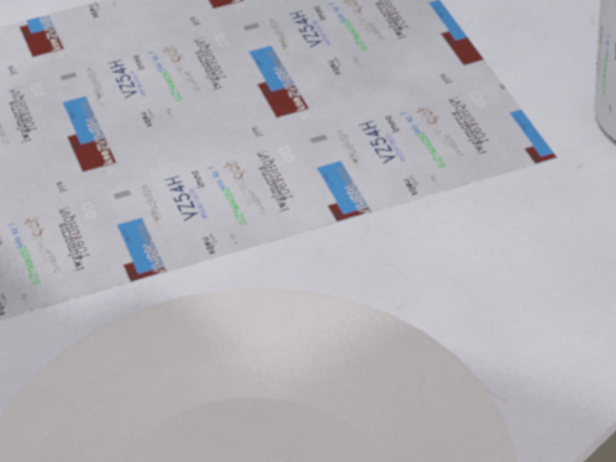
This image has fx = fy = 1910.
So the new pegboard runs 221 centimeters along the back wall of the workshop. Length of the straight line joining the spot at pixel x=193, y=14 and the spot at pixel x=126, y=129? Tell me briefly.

Somewhere around 9.5 centimeters.

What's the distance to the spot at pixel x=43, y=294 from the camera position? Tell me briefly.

Close to 83.6 centimeters.

